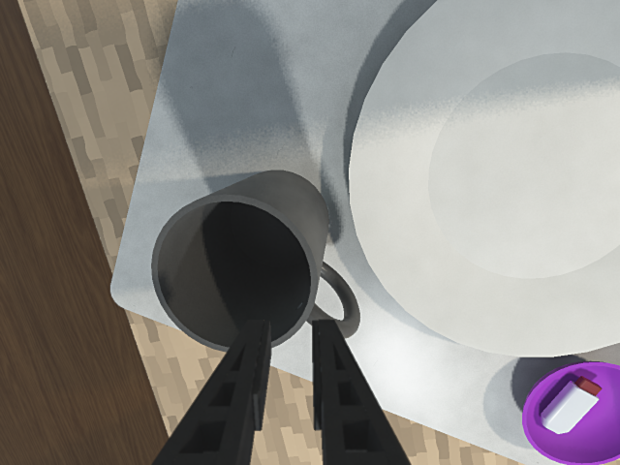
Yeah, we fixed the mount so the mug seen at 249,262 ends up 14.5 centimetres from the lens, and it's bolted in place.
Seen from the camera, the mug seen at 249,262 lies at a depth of 14.5 centimetres.
